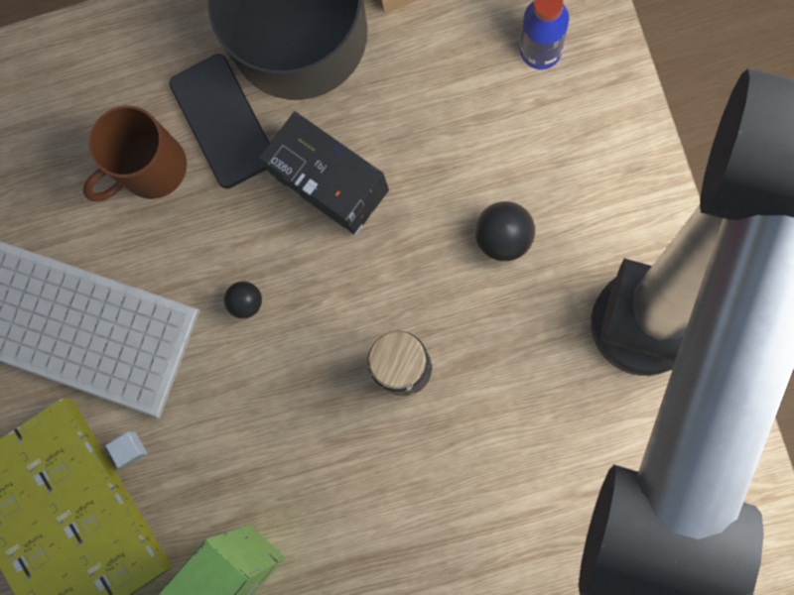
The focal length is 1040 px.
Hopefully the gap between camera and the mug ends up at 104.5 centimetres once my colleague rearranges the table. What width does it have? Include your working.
Distance from the camera ≈ 116.2 cm
Opposite edges: (90, 153), (184, 153)
Size in the image = 184 - 90 = 94 px
Real size = distance from the camera · size in the image / focal length = 116.2 · 94 / 1040 = 10.5 cm
